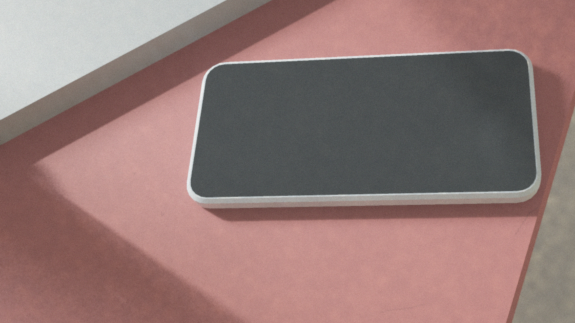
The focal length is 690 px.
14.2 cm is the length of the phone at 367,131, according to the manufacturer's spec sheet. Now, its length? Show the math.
True size = 14.2 cm, as given
So the length is 14.2 cm.
